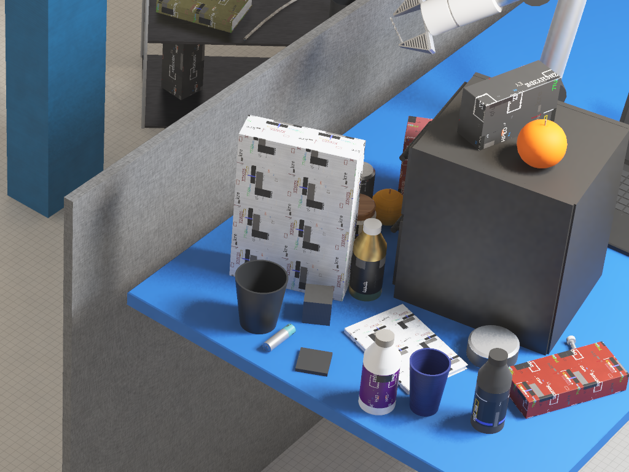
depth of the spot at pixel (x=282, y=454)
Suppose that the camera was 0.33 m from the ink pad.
Around 4.9 m.
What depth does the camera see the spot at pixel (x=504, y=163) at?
3.66 m, roughly.
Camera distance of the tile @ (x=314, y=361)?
About 3.72 m from the camera.
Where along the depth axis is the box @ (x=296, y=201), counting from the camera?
Depth: 3.75 m.
